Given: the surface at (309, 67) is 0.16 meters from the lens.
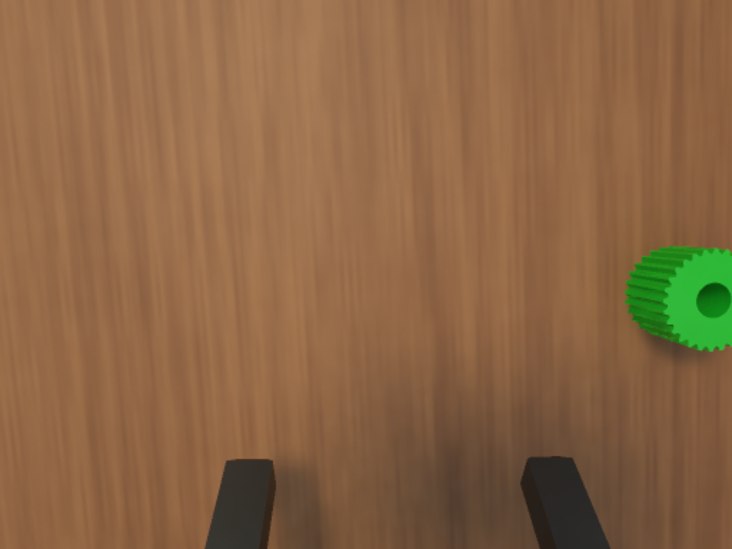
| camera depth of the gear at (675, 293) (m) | 0.15 |
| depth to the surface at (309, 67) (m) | 0.16 |
